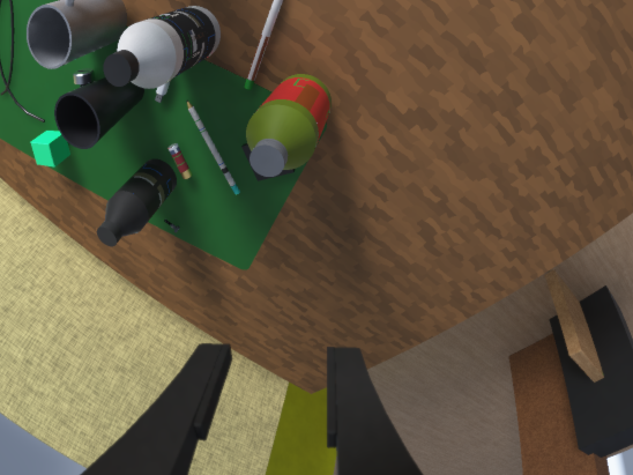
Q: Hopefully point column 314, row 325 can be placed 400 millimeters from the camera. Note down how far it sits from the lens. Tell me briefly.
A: I'd say 687 millimeters.
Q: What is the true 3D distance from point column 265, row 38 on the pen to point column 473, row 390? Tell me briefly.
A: Close to 2290 millimeters.
